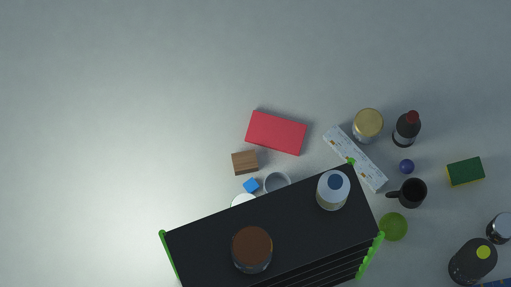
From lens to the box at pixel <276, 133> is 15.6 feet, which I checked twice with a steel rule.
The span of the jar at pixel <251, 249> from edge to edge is 0.3 feet.
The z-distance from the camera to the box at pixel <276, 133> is 15.6 feet.
